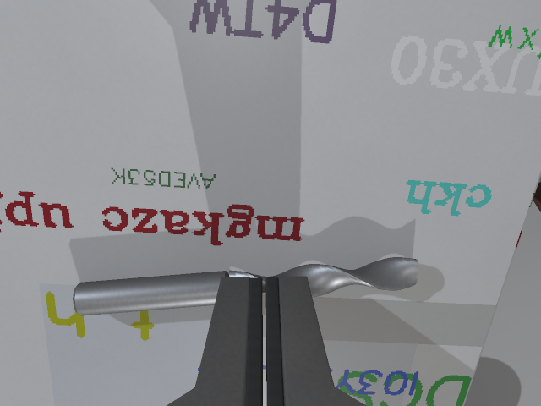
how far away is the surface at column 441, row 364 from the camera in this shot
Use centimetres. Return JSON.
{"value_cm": 13}
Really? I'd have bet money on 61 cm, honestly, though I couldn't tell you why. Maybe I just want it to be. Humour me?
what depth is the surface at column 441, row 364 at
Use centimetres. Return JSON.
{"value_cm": 13}
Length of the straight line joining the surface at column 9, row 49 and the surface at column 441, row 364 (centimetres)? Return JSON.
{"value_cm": 11.8}
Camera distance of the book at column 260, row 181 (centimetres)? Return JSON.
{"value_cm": 10.6}
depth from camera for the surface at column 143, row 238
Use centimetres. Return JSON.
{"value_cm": 11.1}
